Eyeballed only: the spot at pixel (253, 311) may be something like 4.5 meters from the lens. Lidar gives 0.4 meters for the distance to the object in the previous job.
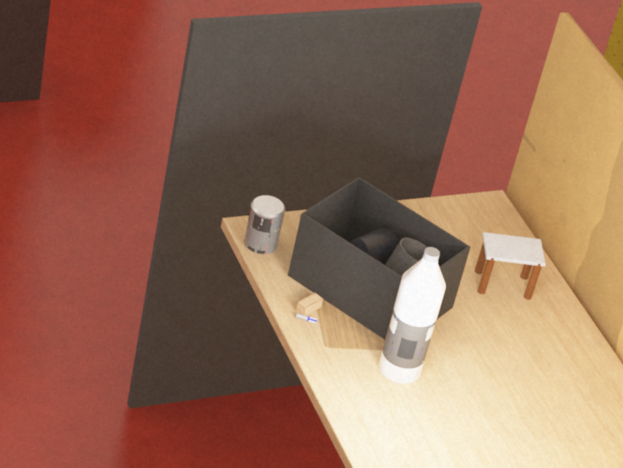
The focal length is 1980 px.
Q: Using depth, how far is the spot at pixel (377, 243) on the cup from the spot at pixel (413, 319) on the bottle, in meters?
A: About 0.3 meters.
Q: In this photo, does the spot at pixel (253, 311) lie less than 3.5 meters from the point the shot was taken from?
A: No.
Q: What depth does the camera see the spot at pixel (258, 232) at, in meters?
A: About 4.2 meters.
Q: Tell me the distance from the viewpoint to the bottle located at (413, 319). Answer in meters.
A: About 3.9 meters.
